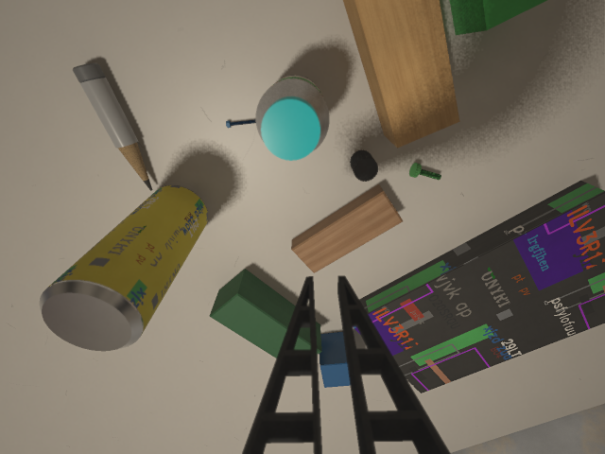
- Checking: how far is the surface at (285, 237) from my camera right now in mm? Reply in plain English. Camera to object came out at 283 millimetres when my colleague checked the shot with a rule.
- The range from the camera to the surface at (285, 237) is 283mm.
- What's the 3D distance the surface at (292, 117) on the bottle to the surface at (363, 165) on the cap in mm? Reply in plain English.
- The Euclidean distance from the surface at (292, 117) on the bottle to the surface at (363, 165) on the cap measures 97mm.
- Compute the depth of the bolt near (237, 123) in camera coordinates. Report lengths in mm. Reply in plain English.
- The scene depth at the bolt near (237, 123) is 225mm.
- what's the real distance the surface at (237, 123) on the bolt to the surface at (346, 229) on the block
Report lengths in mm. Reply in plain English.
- A straight line from the surface at (237, 123) on the bolt to the surface at (346, 229) on the block would be 127mm long.
